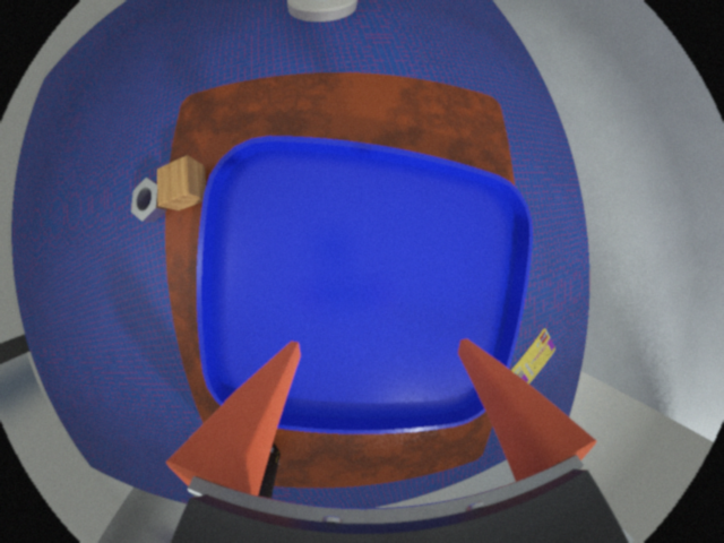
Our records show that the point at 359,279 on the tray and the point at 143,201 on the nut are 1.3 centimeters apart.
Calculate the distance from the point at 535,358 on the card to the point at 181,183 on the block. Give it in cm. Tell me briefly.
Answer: Roughly 43.8 centimeters.
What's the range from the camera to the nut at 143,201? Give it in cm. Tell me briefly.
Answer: The camera is 17.3 centimeters from the nut at 143,201.
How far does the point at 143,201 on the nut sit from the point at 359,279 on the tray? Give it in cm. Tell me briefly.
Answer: Roughly 24.3 centimeters. The 1.3 centimeters figure must have the wrong number or unit.
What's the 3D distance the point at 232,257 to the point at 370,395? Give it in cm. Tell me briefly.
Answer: Straight line: 19 centimeters.
